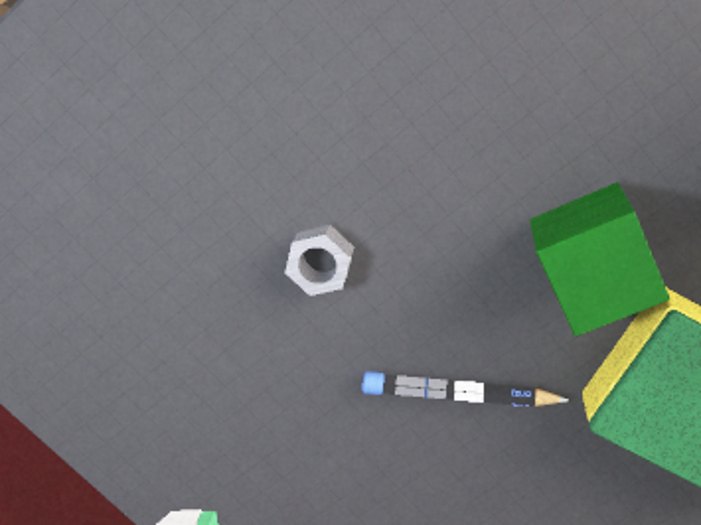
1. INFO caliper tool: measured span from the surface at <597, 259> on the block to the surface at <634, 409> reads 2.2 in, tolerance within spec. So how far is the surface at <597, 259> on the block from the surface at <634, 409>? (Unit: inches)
2.2 in, as you mentioned.
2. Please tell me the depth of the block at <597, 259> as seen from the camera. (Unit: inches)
9.3 in.
